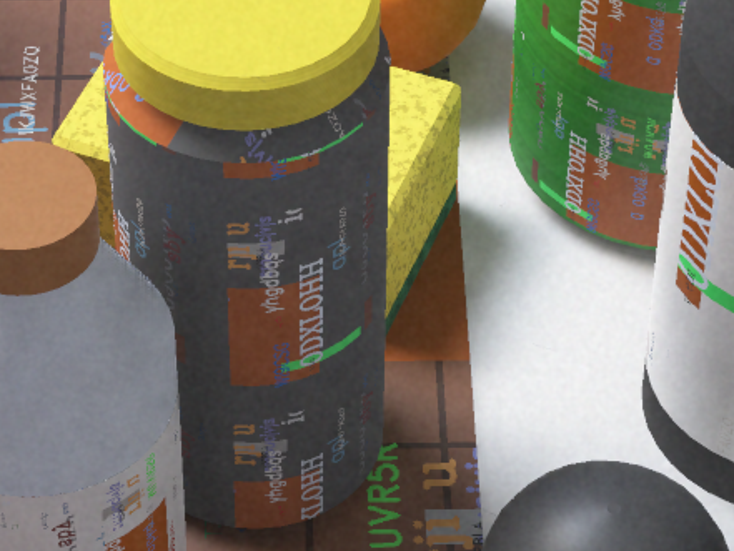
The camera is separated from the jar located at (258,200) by 625 mm.
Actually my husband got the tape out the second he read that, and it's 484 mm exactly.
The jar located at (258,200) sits 484 mm from the camera.
